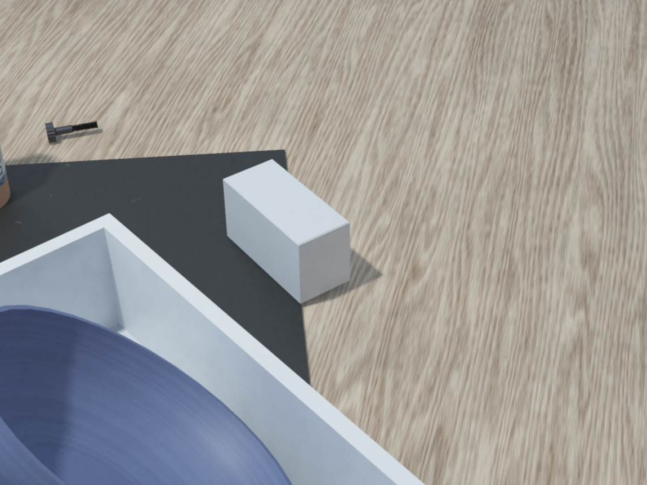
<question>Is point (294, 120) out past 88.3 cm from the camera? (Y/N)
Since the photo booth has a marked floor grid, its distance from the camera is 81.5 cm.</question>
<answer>N.</answer>
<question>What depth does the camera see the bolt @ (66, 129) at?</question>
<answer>79.5 cm.</answer>
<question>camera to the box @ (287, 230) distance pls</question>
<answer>64.8 cm.</answer>
